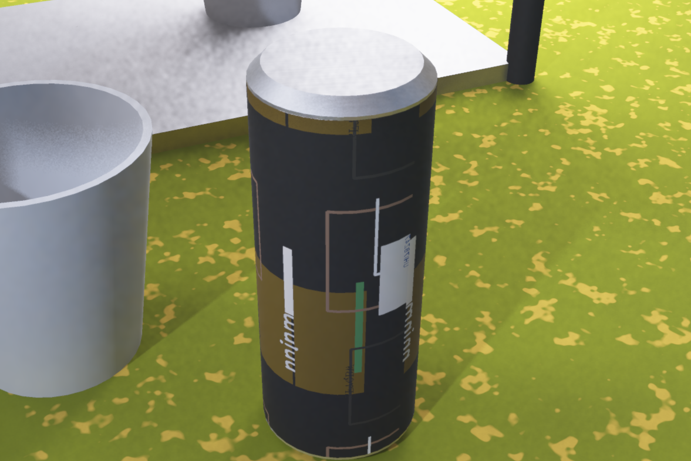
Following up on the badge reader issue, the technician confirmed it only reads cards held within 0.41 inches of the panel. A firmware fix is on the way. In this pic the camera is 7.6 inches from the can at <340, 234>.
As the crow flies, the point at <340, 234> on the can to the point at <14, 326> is 3.6 inches.
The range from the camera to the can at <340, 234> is 7.6 inches.
